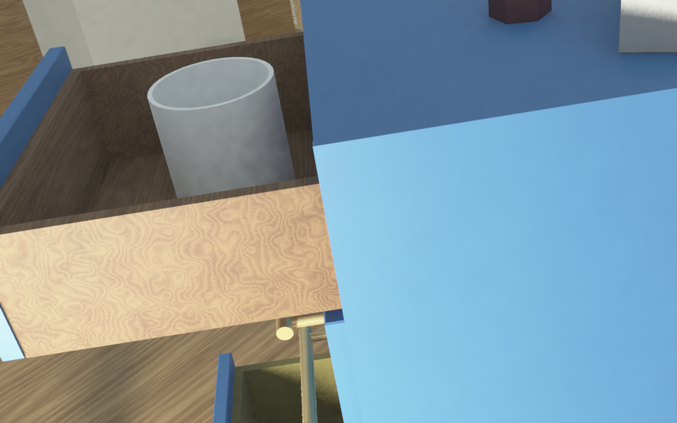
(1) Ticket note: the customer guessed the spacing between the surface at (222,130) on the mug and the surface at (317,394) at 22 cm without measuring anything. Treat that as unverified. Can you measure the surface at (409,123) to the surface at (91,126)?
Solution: ~30.5 cm
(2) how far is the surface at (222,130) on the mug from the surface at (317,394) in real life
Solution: ~37.7 cm
